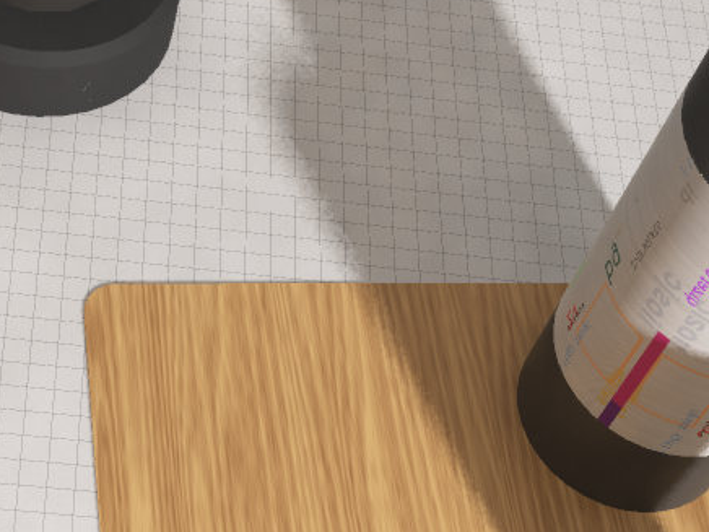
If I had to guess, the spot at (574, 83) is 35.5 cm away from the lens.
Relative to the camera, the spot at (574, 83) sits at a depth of 69.3 cm.
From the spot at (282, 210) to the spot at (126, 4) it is 9.3 cm.
